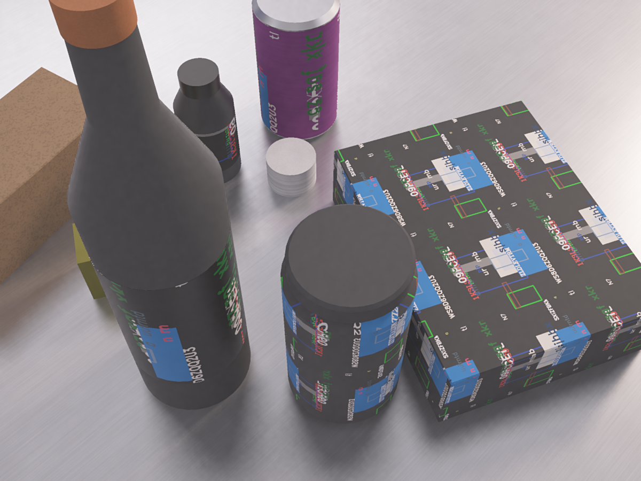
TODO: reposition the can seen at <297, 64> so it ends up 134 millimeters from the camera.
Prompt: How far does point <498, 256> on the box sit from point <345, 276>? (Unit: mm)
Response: ~154 millimeters

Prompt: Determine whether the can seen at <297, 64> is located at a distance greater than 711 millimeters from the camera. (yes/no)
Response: no

